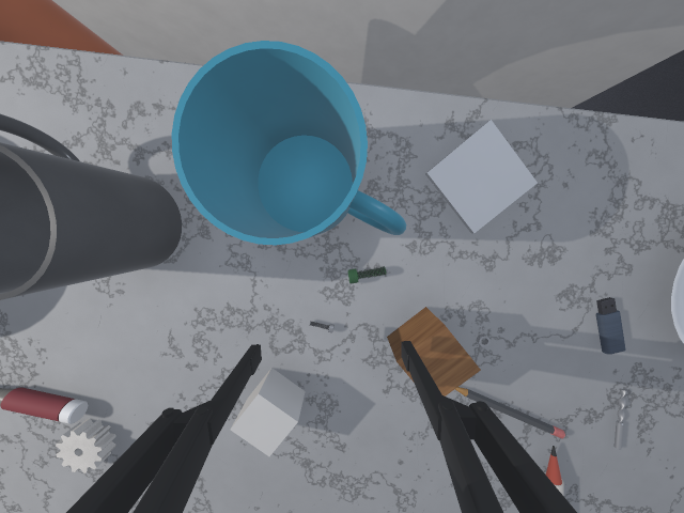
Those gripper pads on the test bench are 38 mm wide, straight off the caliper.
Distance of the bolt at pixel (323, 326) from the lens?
234 mm

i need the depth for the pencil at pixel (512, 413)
240 mm

